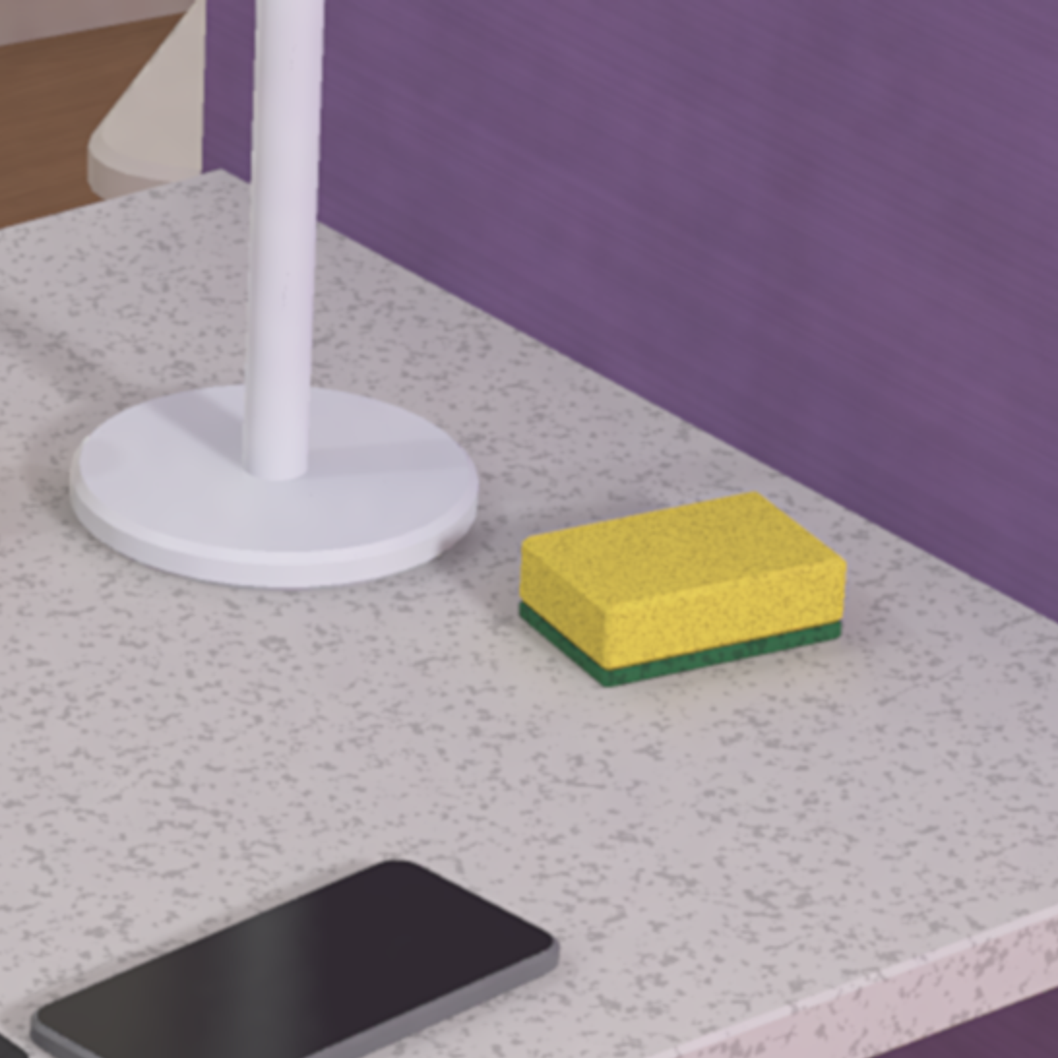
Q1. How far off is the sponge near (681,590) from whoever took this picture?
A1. 2.37 metres

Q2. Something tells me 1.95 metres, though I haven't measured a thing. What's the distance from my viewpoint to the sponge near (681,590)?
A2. 2.37 metres

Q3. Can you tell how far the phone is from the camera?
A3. 2.18 metres

